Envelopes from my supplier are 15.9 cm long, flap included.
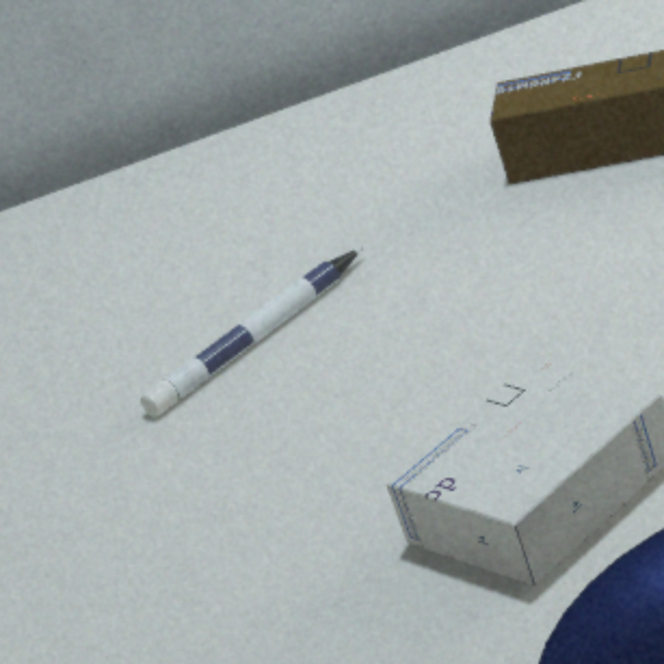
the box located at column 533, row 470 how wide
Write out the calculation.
Depth ~ 121.9 cm
Edge pixels: (439, 552), (634, 387)
Apparent size = sqrt((634 - 439)**2 + (552 - 387)**2) = 255 px
Focal length ~ 2870 px
True size = depth * apparent size / focal length = 121.9 * 255 / 2870 = 10.8 cm
